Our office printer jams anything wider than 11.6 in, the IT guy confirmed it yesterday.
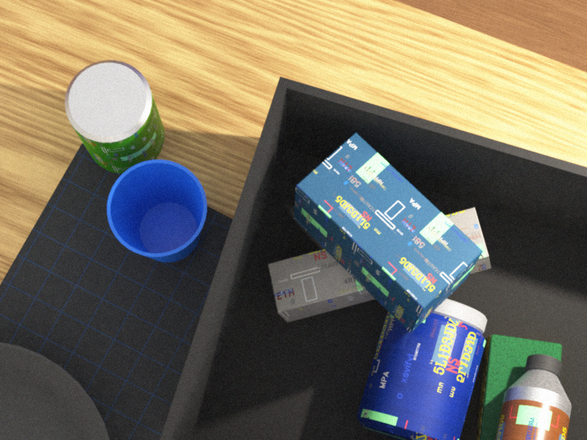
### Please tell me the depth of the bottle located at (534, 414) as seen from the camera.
34.4 in

